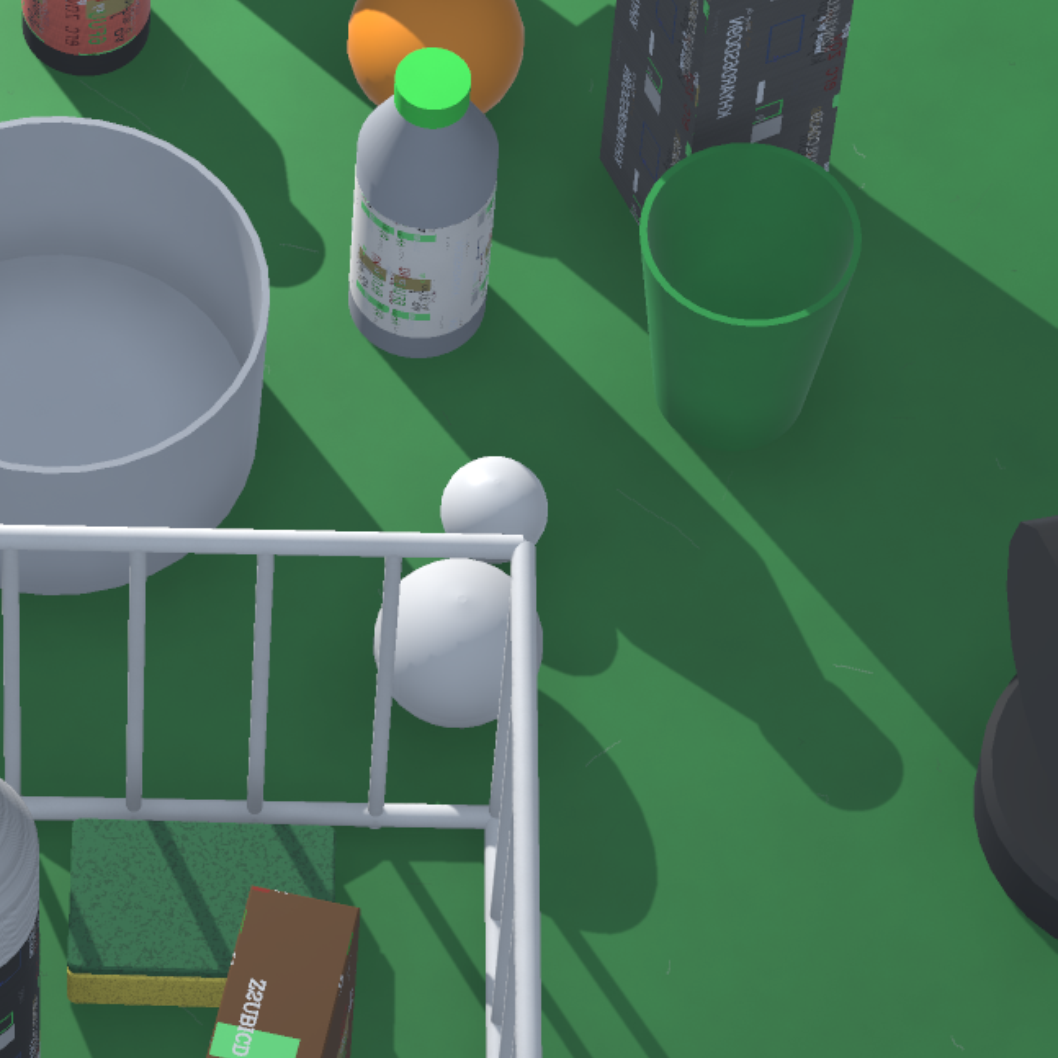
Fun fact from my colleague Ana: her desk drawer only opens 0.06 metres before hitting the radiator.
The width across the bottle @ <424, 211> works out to 0.06 metres.
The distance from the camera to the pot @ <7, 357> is 3.09 metres.
